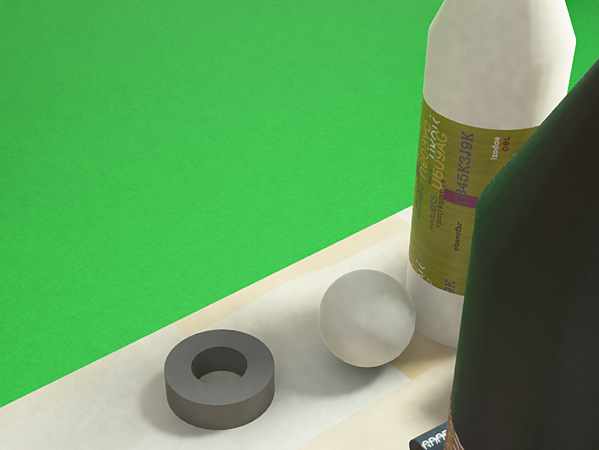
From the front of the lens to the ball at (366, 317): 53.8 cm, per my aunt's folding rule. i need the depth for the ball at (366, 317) 53.8 cm
